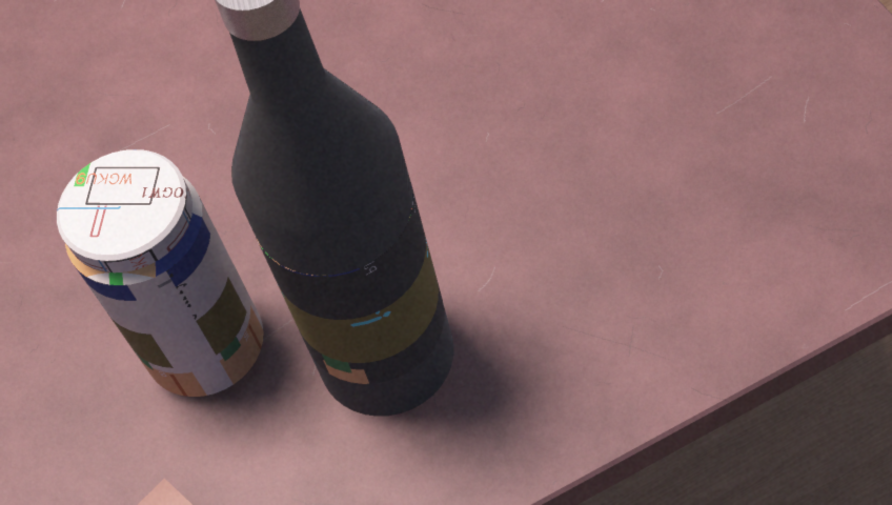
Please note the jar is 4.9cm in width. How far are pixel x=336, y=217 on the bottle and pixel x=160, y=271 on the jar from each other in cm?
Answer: About 8.5cm
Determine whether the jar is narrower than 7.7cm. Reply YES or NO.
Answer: YES
